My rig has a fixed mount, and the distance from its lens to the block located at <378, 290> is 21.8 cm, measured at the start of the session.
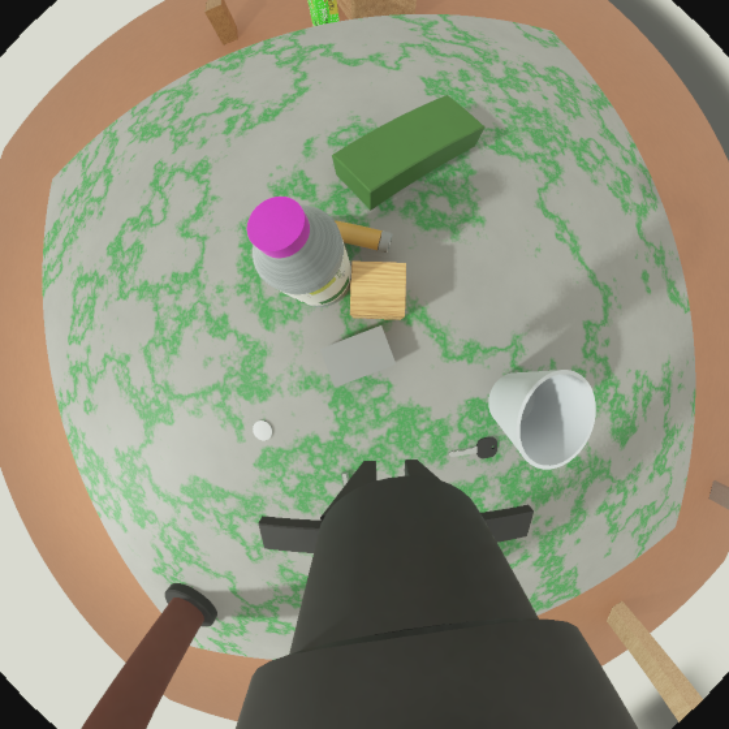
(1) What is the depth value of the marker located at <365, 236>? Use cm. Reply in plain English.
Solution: 23.7 cm from the camera.
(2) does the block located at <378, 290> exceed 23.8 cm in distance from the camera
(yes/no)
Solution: no
